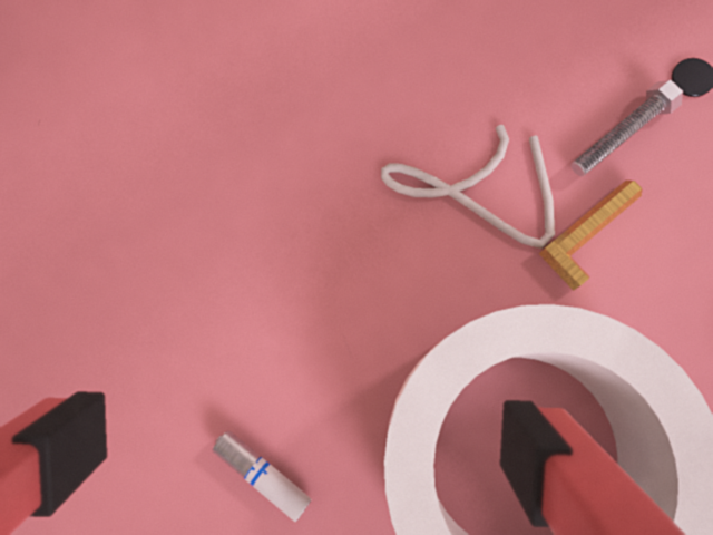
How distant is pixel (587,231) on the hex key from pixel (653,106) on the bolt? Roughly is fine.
6 cm
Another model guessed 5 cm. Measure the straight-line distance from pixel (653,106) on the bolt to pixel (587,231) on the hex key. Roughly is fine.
6 cm
